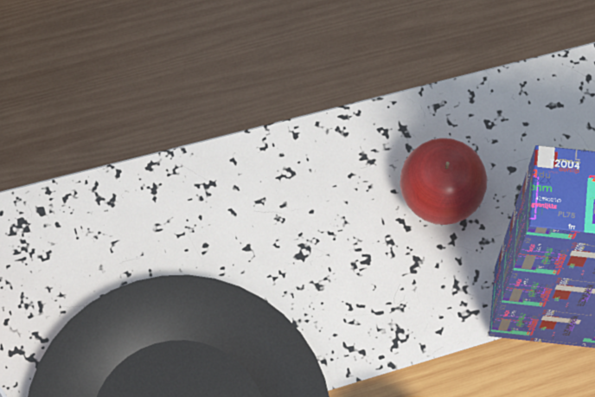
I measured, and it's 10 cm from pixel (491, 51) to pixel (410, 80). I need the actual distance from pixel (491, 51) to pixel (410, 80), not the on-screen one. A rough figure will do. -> 10 cm
